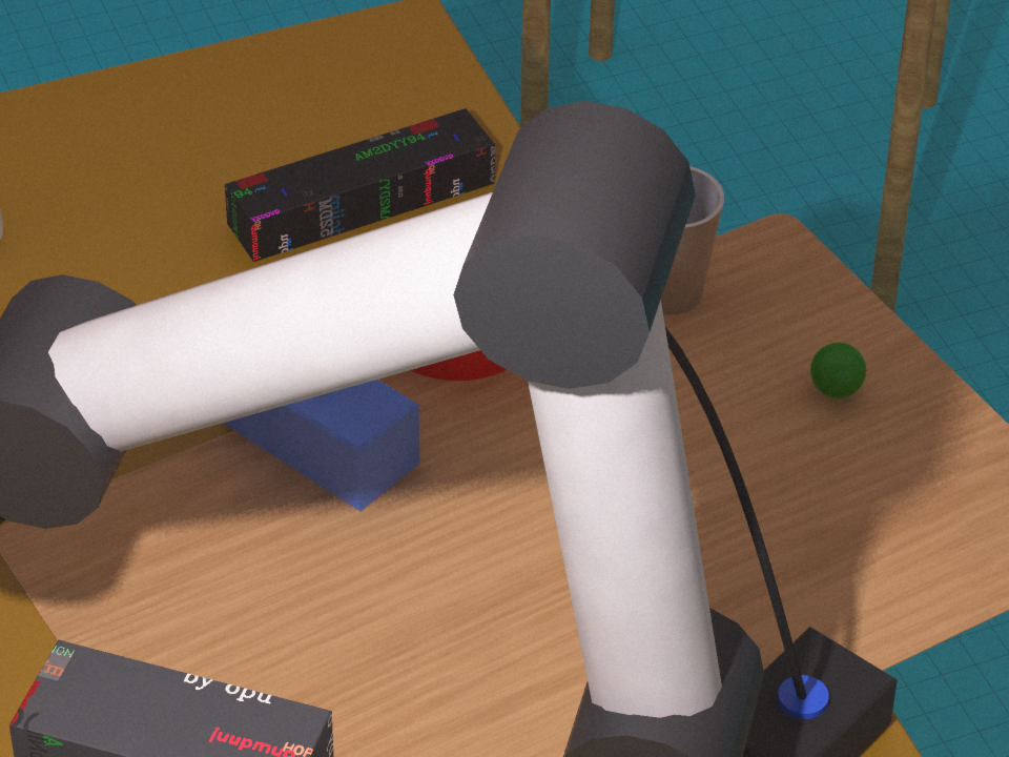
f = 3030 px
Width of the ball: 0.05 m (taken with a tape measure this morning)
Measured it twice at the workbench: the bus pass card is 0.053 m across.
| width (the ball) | 0.05 m |
